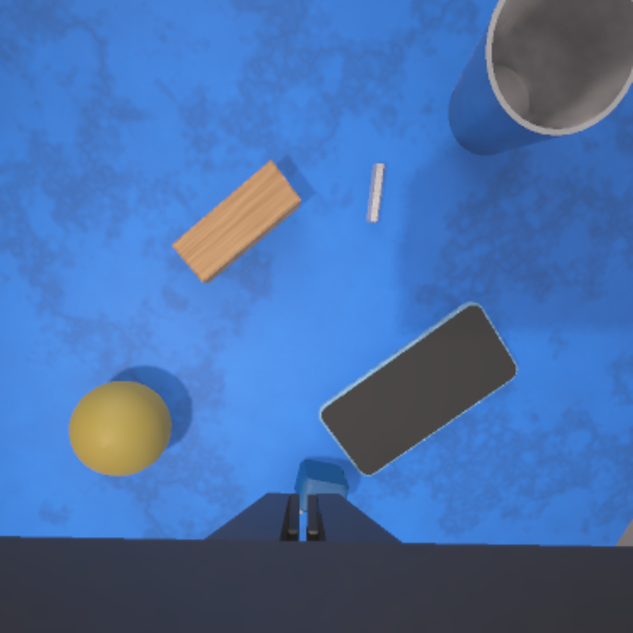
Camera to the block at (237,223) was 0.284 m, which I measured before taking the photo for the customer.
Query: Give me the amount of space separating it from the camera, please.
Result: 0.284 m.
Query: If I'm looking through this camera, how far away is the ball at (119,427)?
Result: 0.251 m.
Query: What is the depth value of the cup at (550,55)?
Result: 0.299 m.
